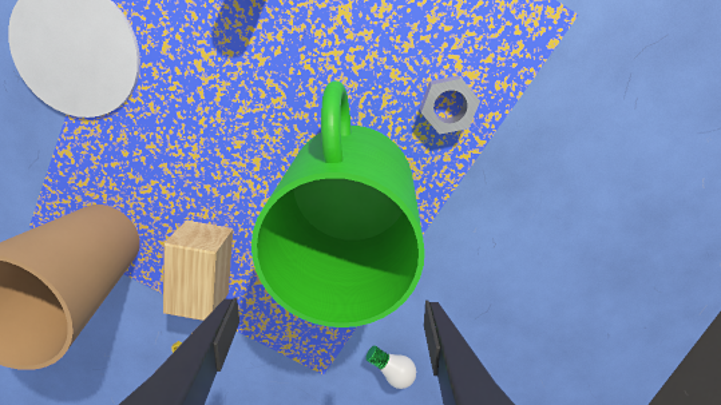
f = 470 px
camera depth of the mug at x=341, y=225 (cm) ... 34.2
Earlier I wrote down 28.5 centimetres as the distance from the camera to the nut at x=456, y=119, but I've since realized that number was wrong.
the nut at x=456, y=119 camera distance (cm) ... 30.2
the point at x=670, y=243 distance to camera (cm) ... 34
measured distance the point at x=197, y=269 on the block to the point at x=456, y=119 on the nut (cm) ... 20.2
